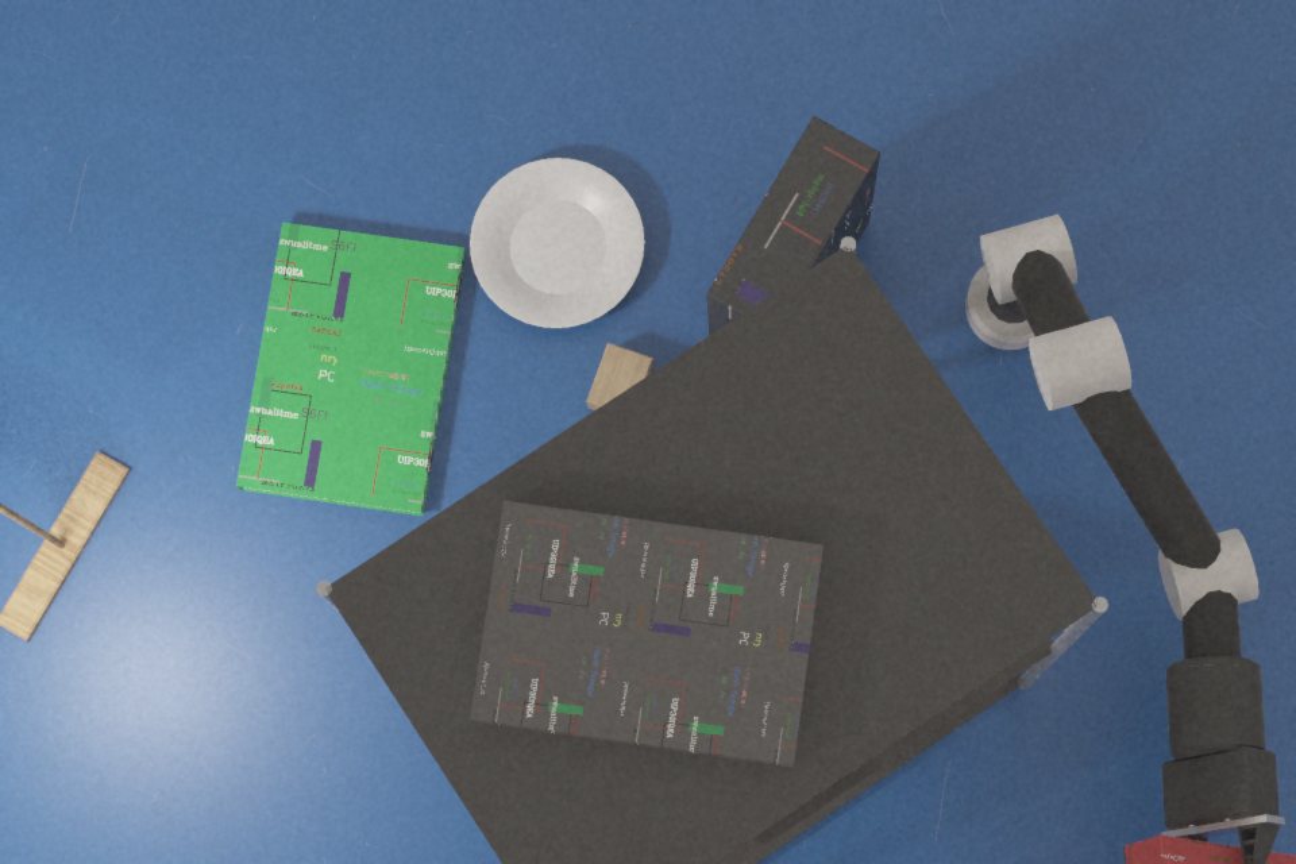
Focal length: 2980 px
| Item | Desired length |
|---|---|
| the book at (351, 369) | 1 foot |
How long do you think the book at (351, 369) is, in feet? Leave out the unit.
0.7
